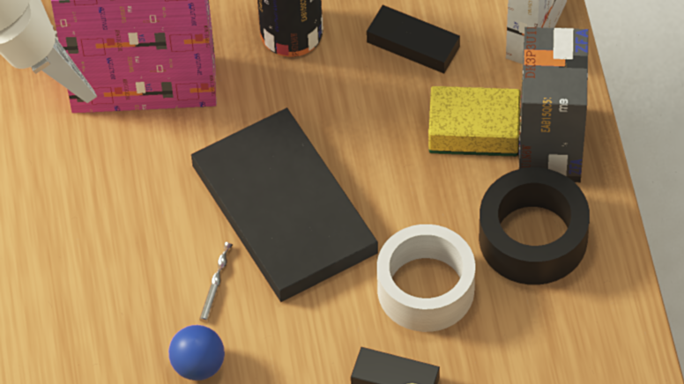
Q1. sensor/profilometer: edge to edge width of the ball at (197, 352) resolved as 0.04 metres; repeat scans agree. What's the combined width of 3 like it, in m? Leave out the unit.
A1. 0.12

